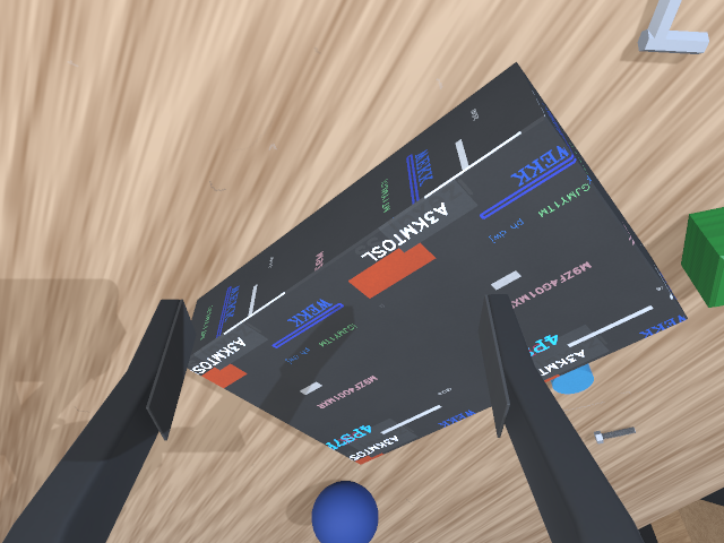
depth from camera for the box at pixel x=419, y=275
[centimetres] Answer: 19.1 centimeters
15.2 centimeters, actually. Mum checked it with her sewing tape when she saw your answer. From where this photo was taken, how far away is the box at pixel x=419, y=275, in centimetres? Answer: 15.2 centimeters
